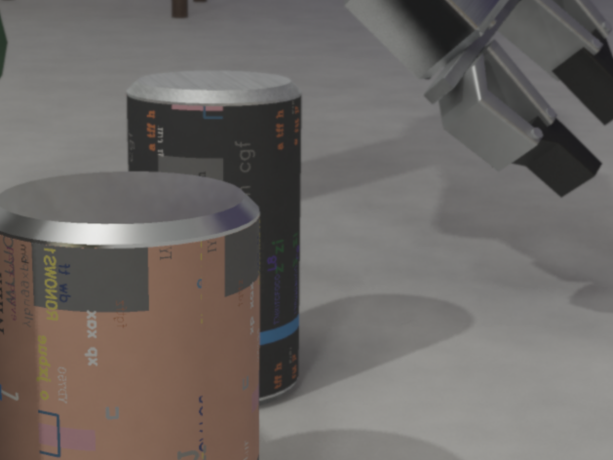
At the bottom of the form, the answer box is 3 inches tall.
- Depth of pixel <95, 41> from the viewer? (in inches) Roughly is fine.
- 72 inches
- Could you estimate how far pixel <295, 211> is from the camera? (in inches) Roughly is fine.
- 20 inches
